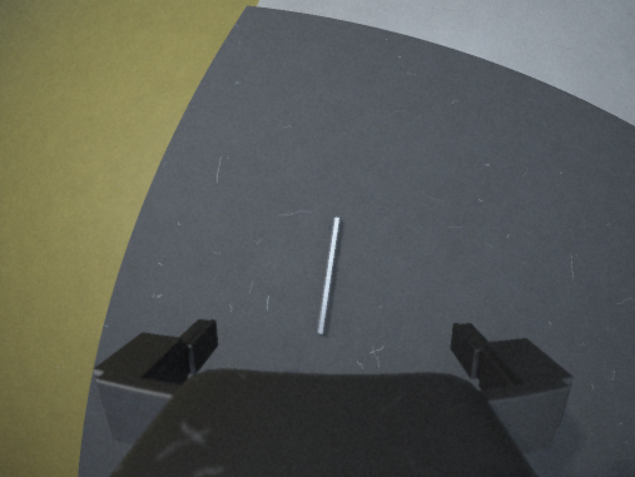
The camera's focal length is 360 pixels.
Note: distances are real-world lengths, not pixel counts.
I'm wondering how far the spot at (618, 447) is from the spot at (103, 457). about 311 mm
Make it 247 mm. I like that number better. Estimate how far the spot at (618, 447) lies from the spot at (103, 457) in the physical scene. about 311 mm
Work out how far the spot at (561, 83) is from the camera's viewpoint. about 198 mm
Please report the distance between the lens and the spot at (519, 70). about 201 mm
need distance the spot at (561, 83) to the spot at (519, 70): about 37 mm
